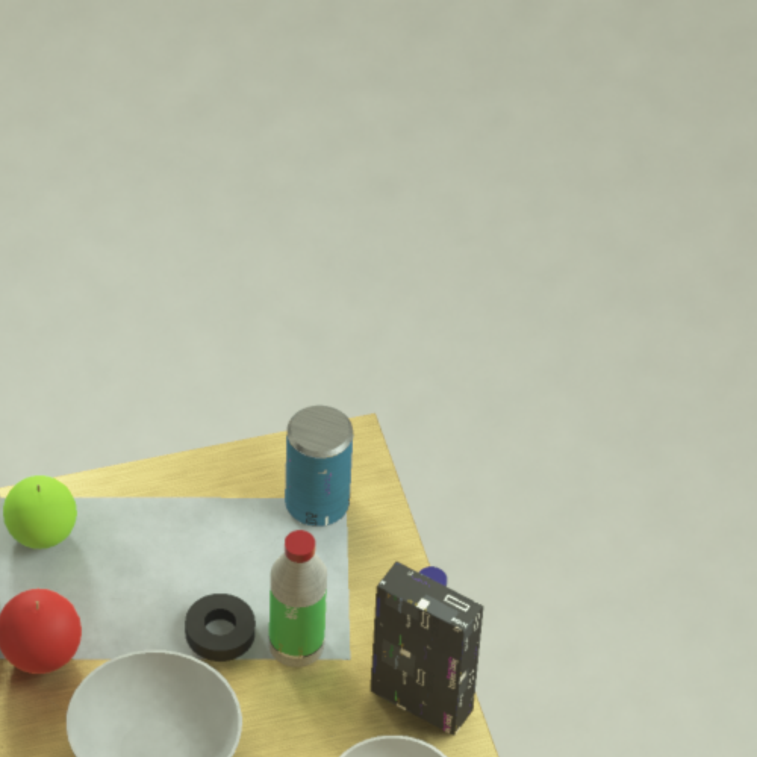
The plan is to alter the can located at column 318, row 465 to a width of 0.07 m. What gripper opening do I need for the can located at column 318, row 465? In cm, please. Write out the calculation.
Depth ≈ 386.6 cm
Endpoints: (287, 465), (350, 467)
Size in the image = sqrt((350 - 287)^2 + (467 - 465)^2) = 63 px
Focal length ≈ 3900 px
Real size = depth * size in the image / focal length = 386.6 * 63 / 3900 = 6.2 cm
